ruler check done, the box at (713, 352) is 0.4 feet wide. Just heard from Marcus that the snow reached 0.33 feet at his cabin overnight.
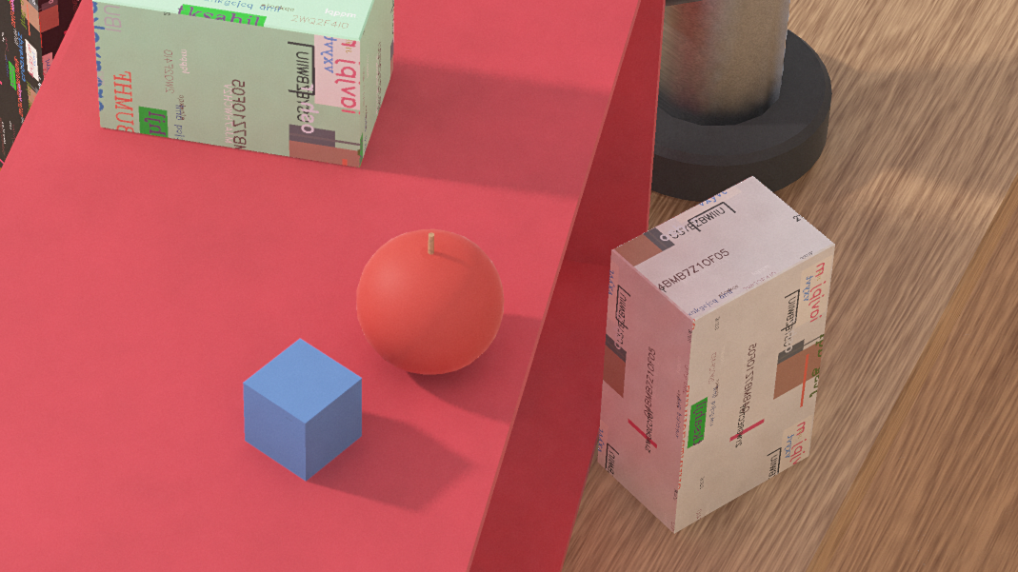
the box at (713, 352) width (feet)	0.4
